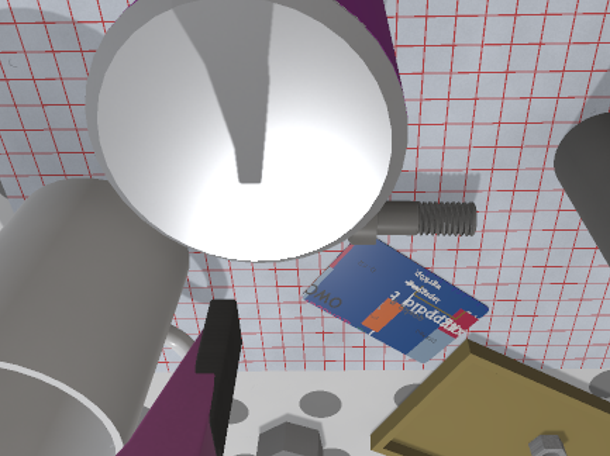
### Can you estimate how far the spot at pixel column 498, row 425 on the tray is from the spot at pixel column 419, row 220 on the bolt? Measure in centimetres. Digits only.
17.9

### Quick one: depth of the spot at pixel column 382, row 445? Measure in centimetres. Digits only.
36.1

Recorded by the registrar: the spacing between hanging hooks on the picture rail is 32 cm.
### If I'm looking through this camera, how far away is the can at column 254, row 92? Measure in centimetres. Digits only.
12.5

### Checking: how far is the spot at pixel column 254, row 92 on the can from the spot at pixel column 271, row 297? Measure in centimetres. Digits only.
19.5

